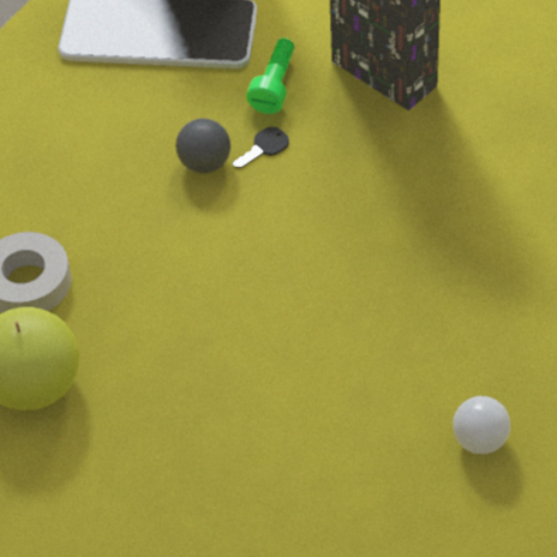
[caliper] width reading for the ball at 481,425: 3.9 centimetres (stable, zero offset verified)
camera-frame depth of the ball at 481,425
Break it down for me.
True size ≈ 3.9 cm (your figure)
Opposite edges: (453, 424), (509, 424)
Size in the image = 509 - 453 = 56 px
Focal length ≈ 1760 px
Depth = focal length × true size / size in the image = 1760 × 3.9 / 56 = 122.6 cm
